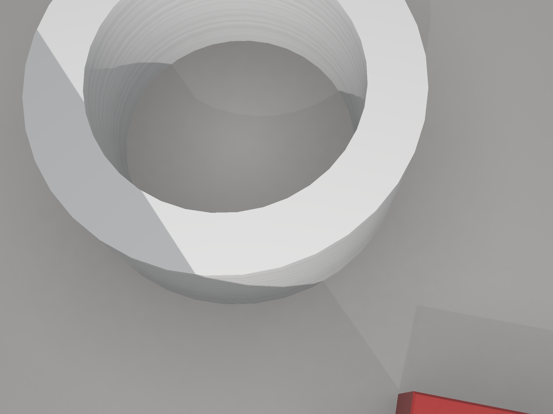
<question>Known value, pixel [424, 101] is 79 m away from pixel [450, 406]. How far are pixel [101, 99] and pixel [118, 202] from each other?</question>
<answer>42 millimeters</answer>
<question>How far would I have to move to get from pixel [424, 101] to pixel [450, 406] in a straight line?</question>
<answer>I think there's been a mix-up: it looks like 79 millimeters, not 79 m.</answer>
